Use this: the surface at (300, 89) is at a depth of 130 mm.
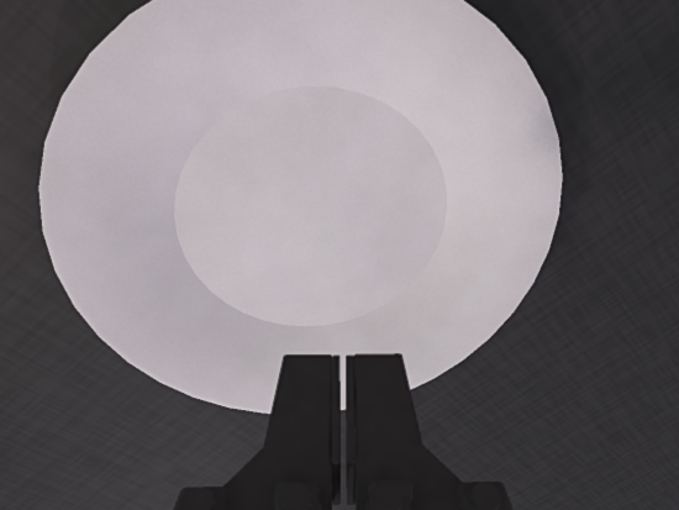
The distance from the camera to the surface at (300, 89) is 130 mm.
